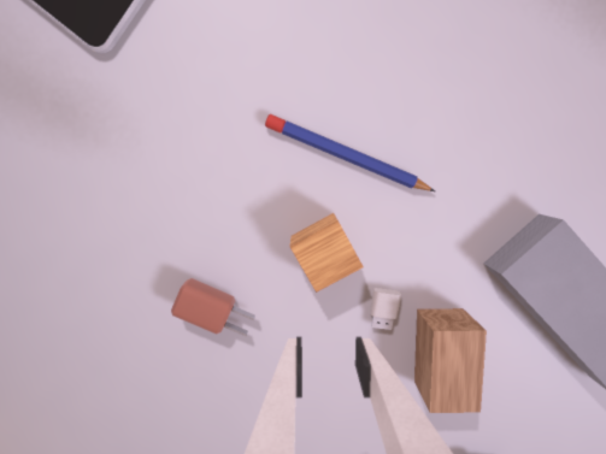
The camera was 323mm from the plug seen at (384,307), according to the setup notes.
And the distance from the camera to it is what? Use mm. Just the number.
323
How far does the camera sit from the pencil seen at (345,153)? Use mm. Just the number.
302
